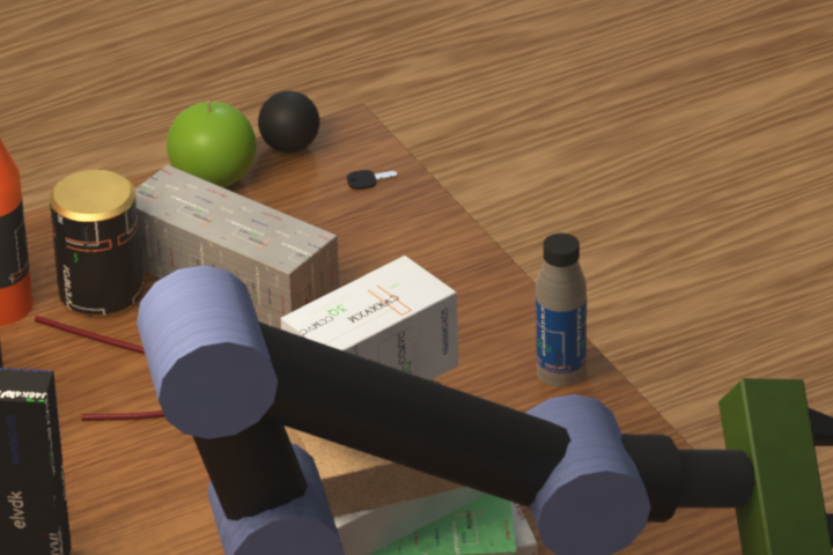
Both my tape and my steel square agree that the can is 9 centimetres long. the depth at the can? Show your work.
True size = 9.0 cm (given)
Edge pixels: (90, 170), (102, 316)
Apparent size = sqrt((102 - 90)^2 + (316 - 170)^2) = 146 px
Focal length: about 3990 px
Distance = focal length * true size / apparent size = 3990 * 9.0 / 146 = 246.0 cm
